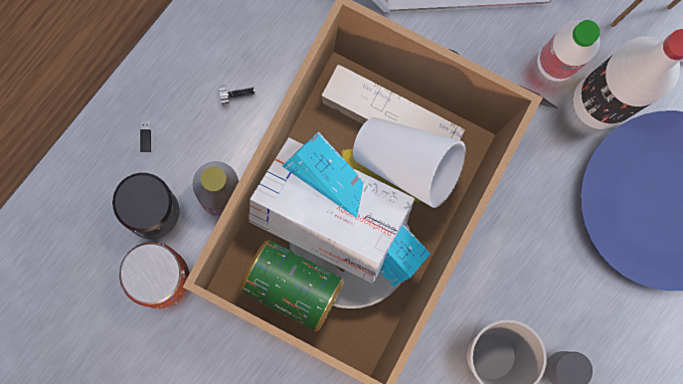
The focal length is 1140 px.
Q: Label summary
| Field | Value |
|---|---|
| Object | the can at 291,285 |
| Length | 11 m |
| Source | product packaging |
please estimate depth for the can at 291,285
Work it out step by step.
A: 11 m can't be right, so I'll go by the picture.
True span ≈ 11.0 cm
Opposite edges: (250, 263), (331, 306)
Span in the image = sqrt((331 - 250)^2 + (306 - 263)^2) = 92 px
Depth = focal length * true span / span in the image = 1140 * 11.0 / 92 = 136.3 cm
